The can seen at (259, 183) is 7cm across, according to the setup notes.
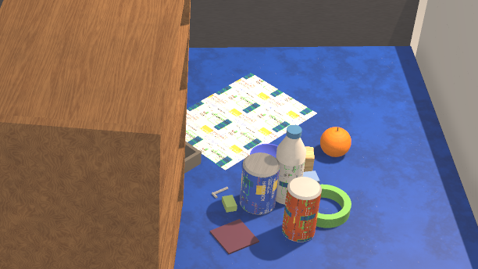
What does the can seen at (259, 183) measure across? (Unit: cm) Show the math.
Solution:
Physical size ≈ 7.0 cm (your figure)
Answer: 7.0 cm
